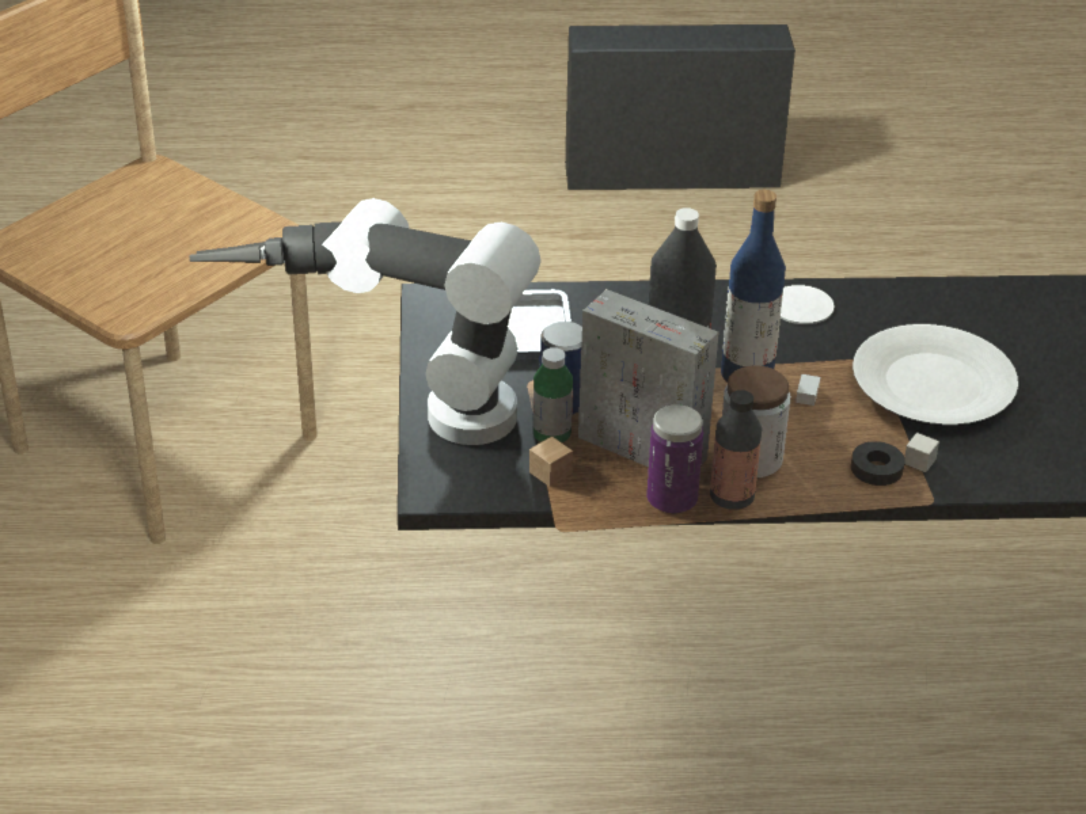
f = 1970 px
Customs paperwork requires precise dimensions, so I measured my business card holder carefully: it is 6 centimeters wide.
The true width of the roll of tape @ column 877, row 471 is 7 centimeters.
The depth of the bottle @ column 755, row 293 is 270 centimeters.
